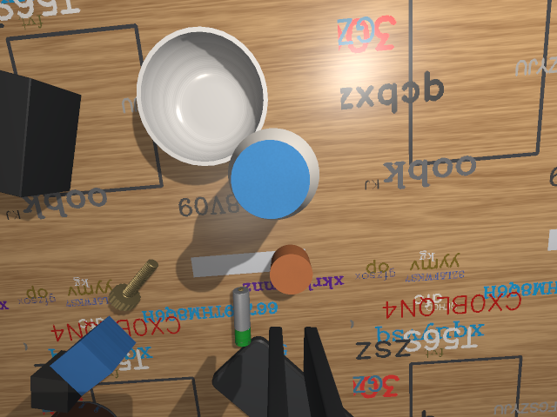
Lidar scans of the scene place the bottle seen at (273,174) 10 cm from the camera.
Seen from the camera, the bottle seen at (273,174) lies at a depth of 10 cm.
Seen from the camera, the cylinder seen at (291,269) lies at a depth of 20.8 cm.
